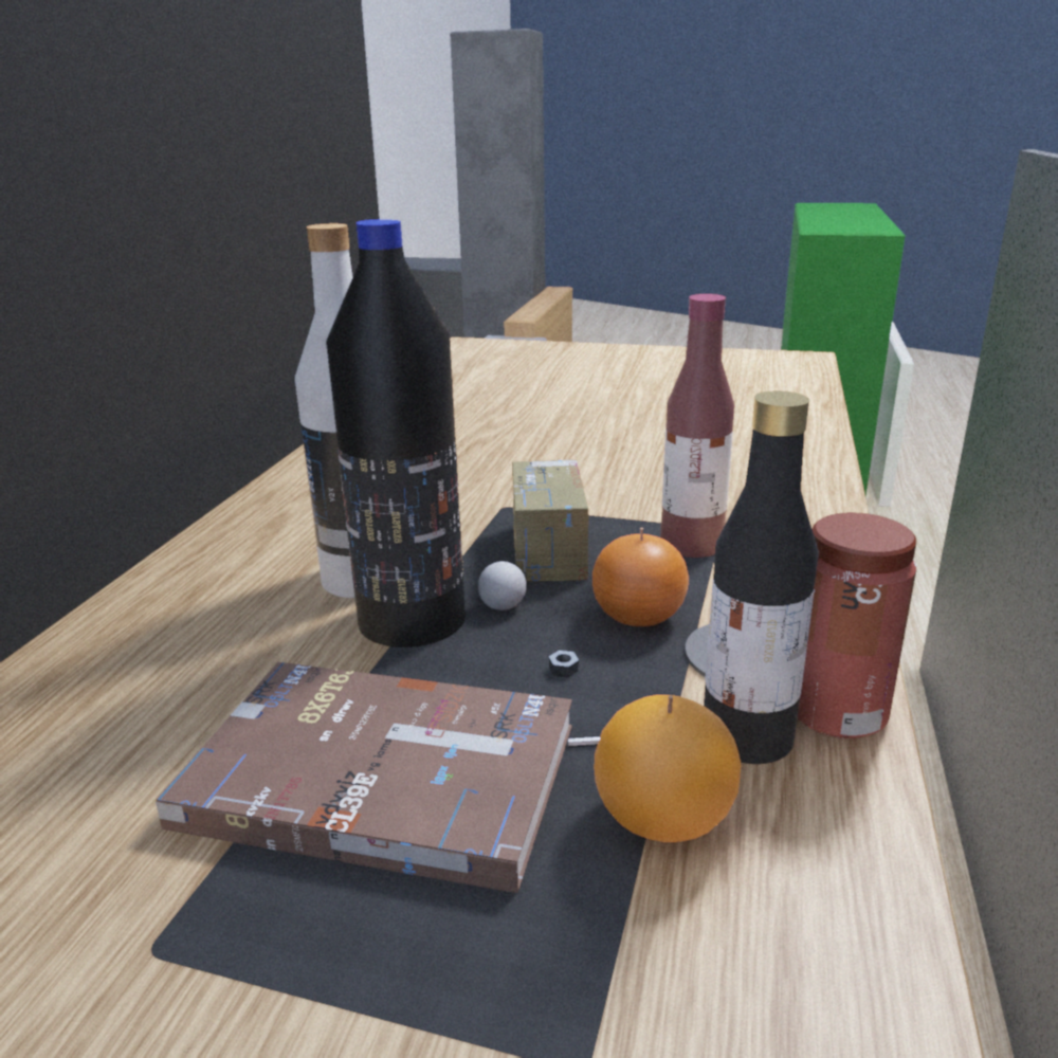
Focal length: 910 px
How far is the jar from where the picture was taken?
55.6 centimetres
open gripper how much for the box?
6.3 centimetres
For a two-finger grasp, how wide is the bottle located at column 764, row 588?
5.8 centimetres
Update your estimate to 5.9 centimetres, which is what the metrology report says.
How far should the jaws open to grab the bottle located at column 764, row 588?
5.9 centimetres
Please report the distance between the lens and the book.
55.1 centimetres
